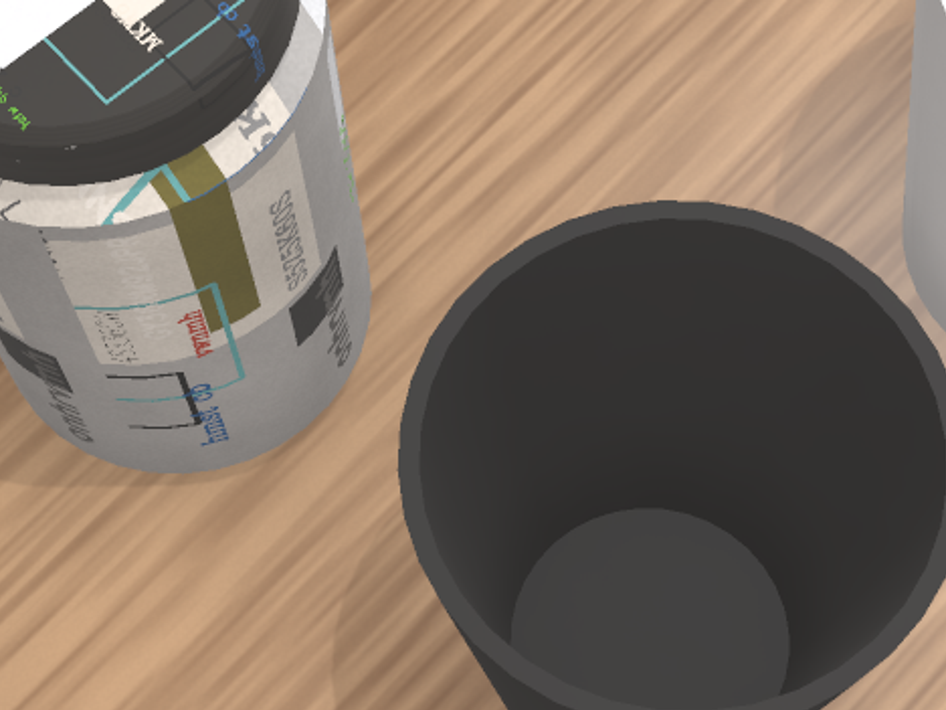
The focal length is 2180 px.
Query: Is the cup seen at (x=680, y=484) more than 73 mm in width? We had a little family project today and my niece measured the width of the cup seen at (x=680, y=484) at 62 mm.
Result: no
